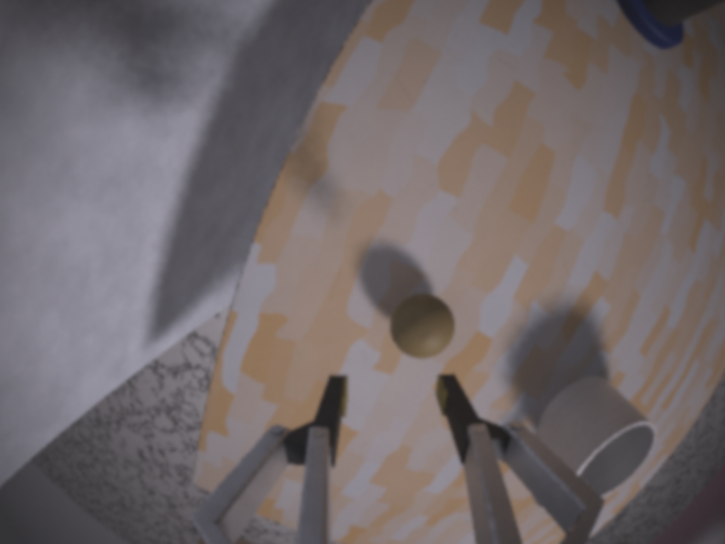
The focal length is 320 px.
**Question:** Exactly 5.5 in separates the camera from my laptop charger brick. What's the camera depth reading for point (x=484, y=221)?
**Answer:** About 8.1 in

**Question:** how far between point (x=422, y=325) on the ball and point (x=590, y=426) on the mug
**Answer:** About 6.4 in

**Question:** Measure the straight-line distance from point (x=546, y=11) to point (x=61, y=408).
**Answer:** About 25.3 in

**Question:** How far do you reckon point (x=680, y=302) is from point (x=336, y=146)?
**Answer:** About 14.1 in

